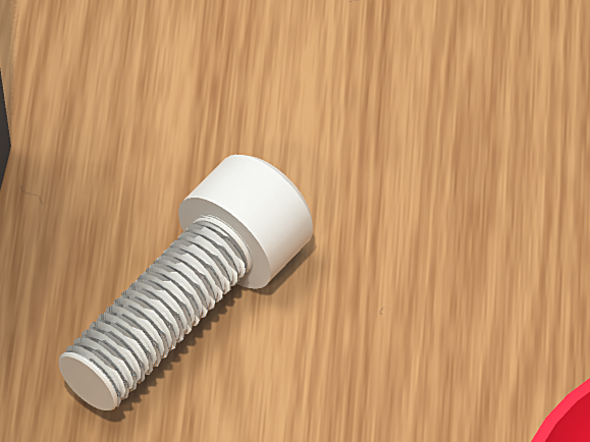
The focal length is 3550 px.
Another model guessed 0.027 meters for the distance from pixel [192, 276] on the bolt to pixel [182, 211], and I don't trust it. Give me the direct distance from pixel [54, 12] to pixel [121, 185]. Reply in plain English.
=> Estimated: 0.066 meters.
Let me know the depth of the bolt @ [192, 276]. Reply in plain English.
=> Estimated at 0.914 meters.
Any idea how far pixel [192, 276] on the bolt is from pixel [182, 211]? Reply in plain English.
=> Close to 0.025 meters.
